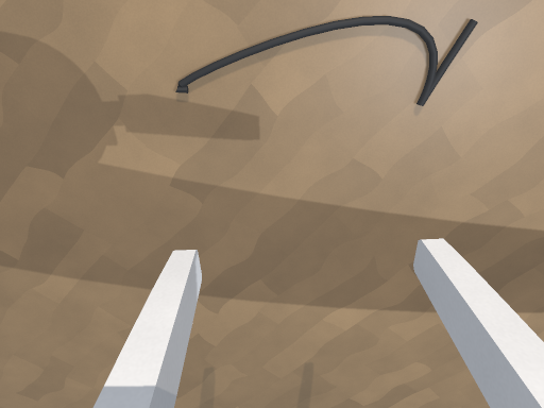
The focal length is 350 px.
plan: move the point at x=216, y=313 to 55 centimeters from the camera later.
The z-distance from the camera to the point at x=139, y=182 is 20.8 centimeters.
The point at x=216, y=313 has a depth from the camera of 26.6 centimeters.
